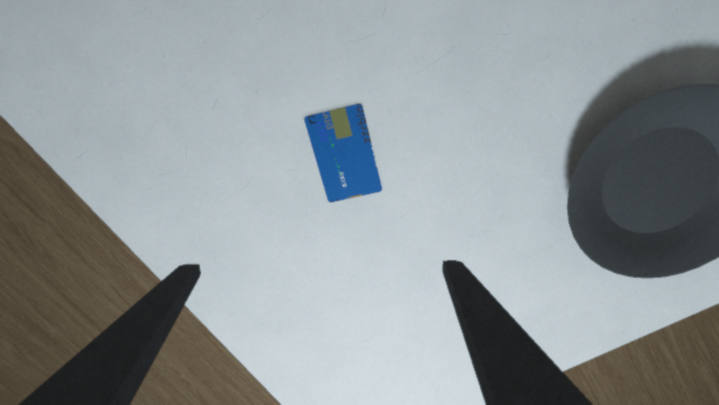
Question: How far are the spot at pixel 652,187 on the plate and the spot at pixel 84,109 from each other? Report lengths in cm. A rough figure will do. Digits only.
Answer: 52

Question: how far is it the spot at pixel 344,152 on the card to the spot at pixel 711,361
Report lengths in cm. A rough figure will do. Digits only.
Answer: 198

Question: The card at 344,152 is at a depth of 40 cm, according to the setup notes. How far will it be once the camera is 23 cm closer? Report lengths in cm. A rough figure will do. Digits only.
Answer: 17

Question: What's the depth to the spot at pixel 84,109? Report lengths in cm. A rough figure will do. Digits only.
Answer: 39

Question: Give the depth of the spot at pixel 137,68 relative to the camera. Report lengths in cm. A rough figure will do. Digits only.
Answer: 37

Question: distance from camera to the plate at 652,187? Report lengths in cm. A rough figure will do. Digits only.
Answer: 40

